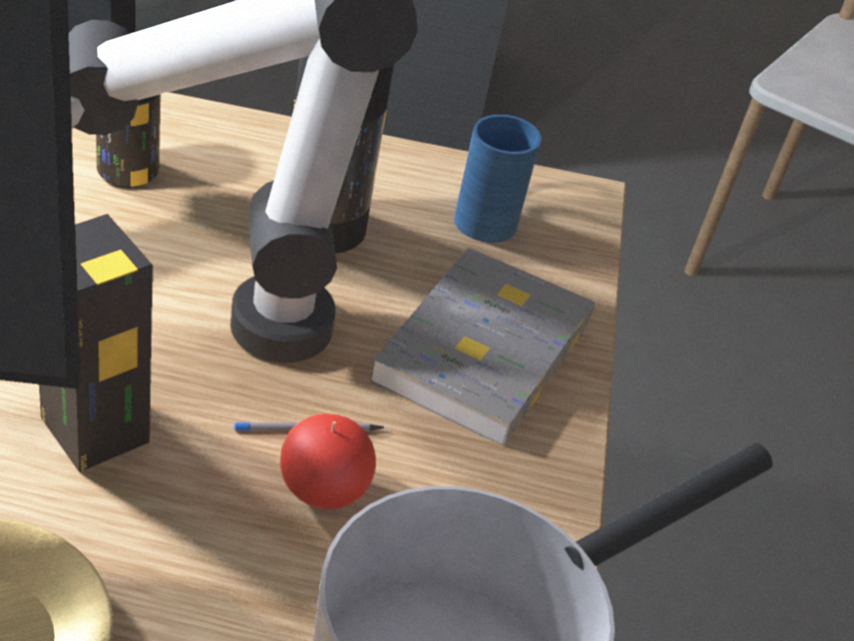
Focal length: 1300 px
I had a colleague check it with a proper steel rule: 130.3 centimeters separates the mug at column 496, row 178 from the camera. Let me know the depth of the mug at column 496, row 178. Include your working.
Depth ≈ 130.3 cm (from the question)
So the depth is 130.3 cm.
